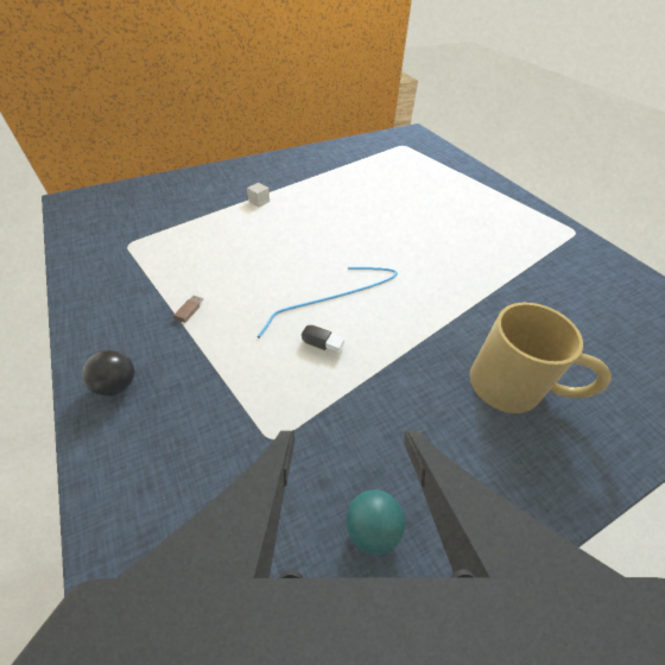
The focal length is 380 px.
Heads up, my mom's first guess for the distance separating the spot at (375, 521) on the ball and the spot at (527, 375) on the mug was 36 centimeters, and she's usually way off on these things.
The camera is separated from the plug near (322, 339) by 40 centimeters.
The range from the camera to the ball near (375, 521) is 26 centimeters.
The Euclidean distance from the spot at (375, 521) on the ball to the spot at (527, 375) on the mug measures 18 centimeters.
